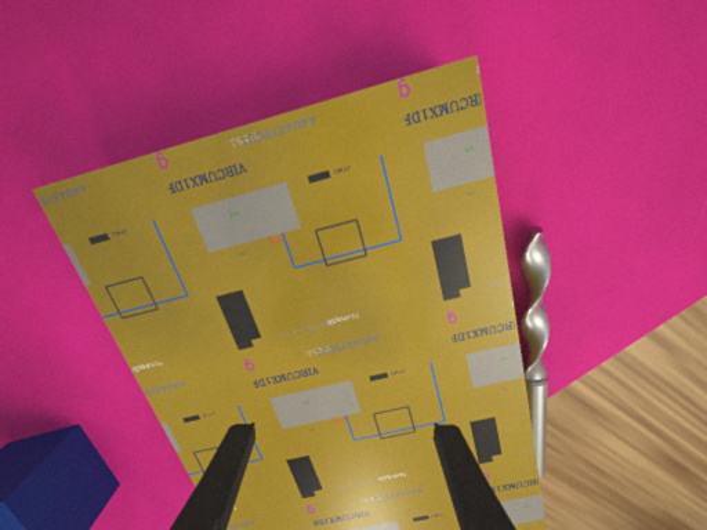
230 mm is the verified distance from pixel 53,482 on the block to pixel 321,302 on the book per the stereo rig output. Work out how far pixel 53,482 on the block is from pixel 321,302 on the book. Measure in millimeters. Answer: 230
